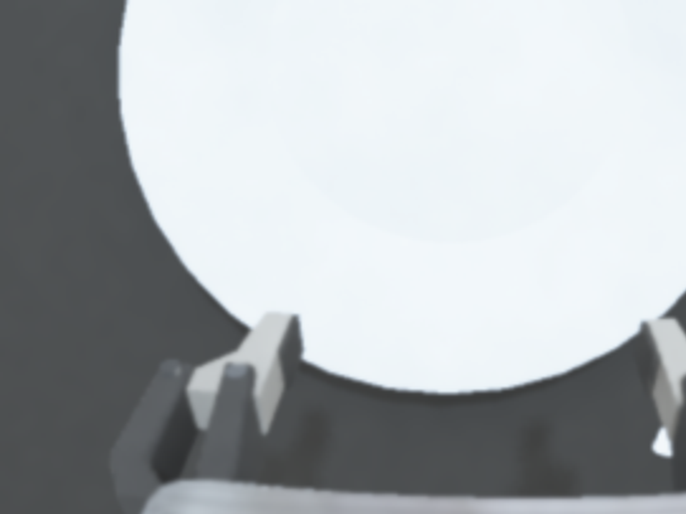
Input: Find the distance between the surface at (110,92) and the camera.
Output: 0.263 meters
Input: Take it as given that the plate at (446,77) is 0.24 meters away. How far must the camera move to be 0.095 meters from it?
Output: 0.145 meters
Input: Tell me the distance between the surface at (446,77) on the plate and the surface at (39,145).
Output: 0.174 meters
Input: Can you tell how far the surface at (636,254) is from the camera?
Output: 0.229 meters
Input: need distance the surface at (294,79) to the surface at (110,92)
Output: 0.08 meters
